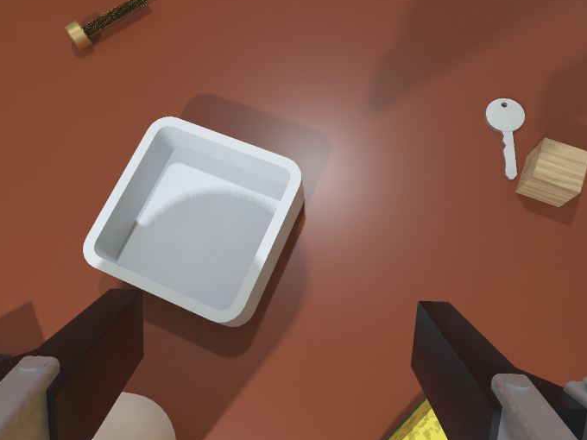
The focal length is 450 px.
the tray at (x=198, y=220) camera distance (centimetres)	29
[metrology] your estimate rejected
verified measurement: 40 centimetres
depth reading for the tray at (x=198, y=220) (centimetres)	40
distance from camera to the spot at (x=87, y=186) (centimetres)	42
